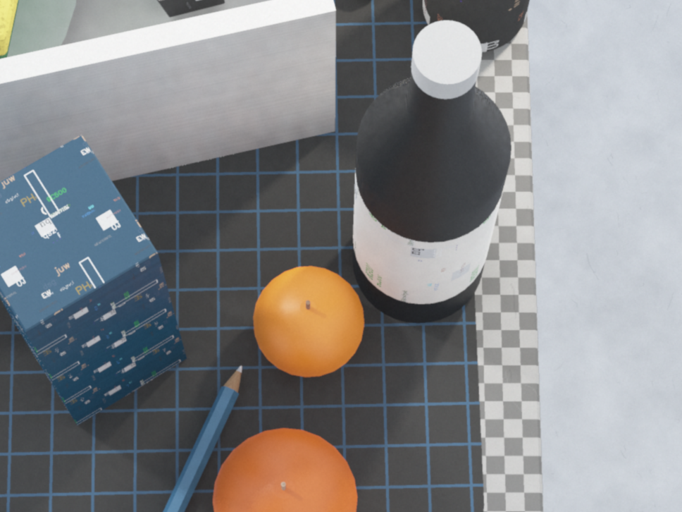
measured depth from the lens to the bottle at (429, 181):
93.7 centimeters
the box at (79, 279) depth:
93.3 centimeters
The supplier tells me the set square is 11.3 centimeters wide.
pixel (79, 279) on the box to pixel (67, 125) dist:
15.8 centimeters
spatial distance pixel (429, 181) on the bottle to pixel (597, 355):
99.9 centimeters
